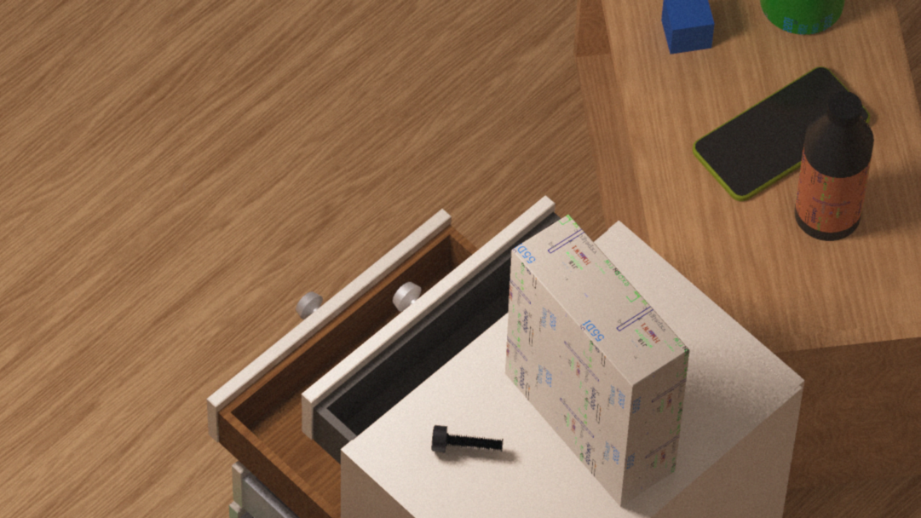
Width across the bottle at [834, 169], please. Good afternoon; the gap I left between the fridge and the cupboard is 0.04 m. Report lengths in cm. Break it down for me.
Distance ≈ 423.8 cm
Opposite edges: (802, 160), (868, 171)
Size in the image = √((868 - 802)² + (171 - 160)²) = 67 px
Focal length ≈ 4740 px
Real size = distance × size in the image / focal length = 423.8 × 67 / 4740 = 6.0 cm
